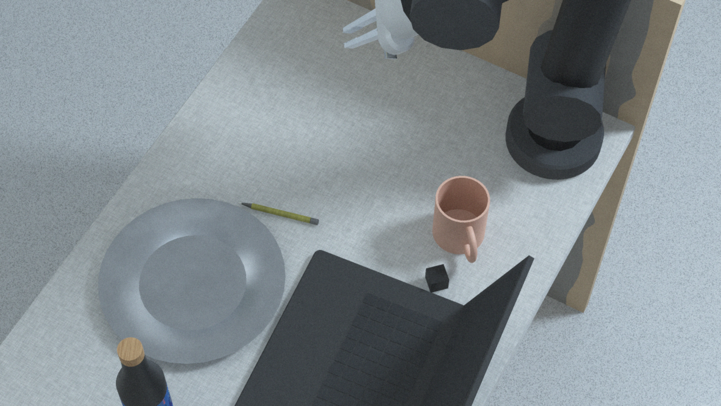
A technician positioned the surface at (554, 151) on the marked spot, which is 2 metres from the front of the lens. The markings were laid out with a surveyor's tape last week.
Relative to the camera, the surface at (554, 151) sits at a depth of 2 metres.
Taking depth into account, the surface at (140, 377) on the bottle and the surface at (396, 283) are 0.42 metres apart.
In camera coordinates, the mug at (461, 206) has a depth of 1.98 metres.
